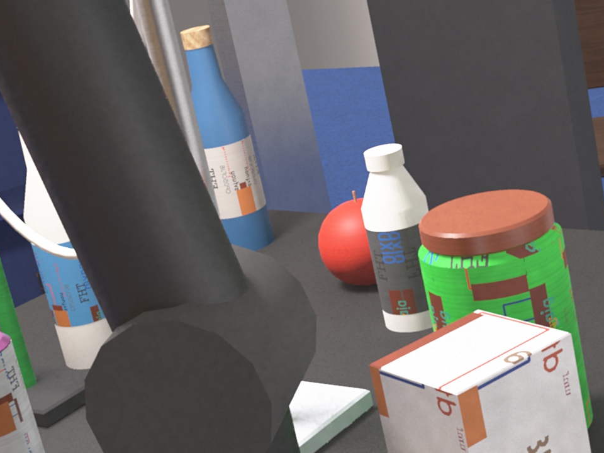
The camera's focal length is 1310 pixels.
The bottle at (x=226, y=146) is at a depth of 131.5 cm.
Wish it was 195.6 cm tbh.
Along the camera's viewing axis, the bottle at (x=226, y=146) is 131.5 cm out.
